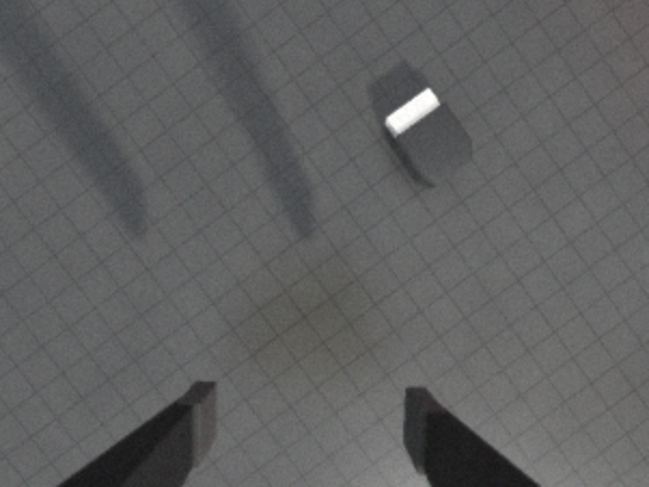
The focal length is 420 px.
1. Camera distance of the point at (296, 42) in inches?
7.4 inches
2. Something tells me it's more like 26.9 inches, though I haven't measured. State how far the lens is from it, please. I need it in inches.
7.4 inches
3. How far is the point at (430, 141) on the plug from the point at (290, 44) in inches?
2.8 inches
